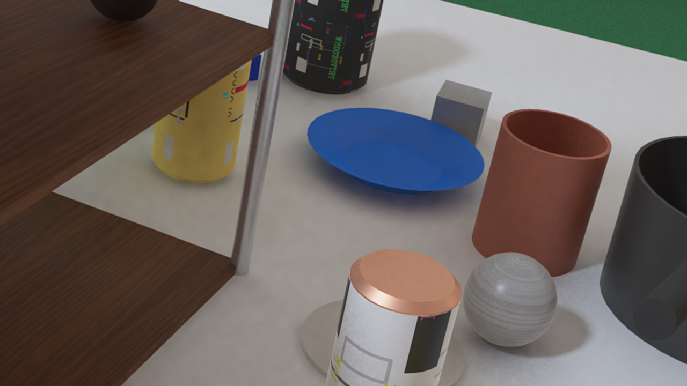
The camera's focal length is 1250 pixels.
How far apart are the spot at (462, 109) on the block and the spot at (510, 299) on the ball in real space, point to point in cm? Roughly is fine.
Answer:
roughly 30 cm
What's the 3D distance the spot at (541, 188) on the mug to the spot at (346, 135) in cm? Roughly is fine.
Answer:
roughly 21 cm
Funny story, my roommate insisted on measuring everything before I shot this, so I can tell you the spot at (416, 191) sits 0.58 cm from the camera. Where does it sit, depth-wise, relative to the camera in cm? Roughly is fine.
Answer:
It looks closer to 94 cm, so I'd double-check that 0.58 cm.
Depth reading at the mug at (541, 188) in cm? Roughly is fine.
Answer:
roughly 84 cm
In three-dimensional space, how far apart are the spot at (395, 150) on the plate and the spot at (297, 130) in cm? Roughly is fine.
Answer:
roughly 8 cm
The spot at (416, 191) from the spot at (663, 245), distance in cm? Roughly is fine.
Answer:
roughly 21 cm
